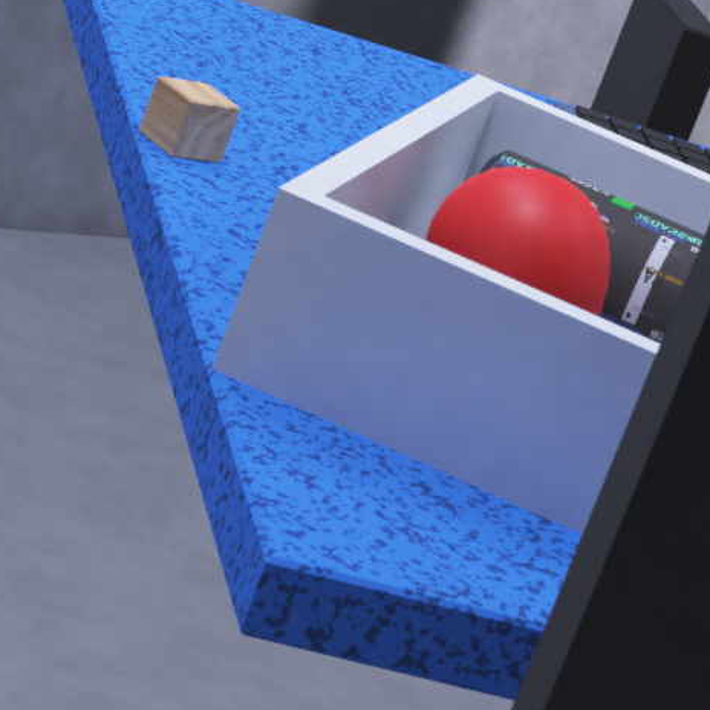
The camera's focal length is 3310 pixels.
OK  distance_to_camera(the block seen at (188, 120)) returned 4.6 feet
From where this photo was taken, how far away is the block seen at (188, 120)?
4.6 feet.
